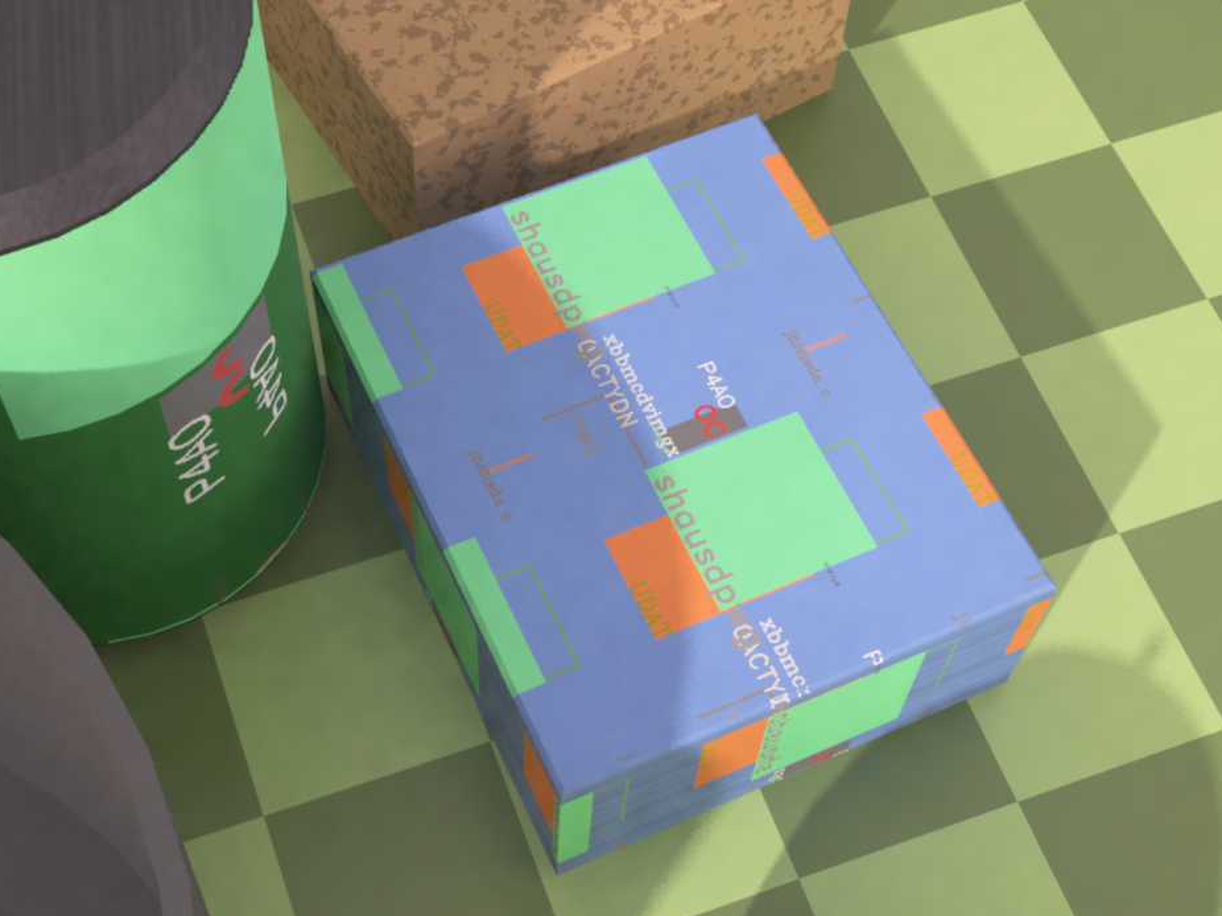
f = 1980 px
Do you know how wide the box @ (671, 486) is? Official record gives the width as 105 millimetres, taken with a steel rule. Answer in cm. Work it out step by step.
Actual span = 10.5 cm (from the question)
So the width is 10.5 cm.
